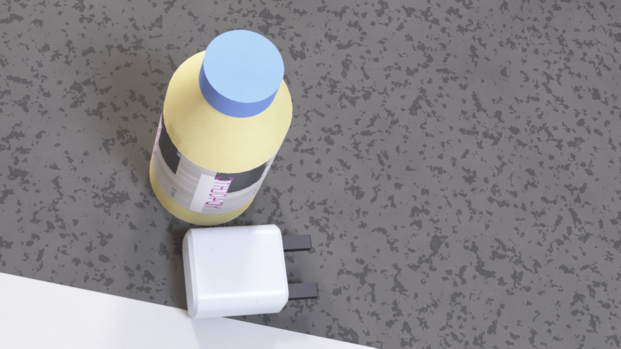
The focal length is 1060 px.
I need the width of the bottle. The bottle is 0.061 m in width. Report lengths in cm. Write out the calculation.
Physical span = 6.1 cm (your figure)
Answer: 6.1 cm
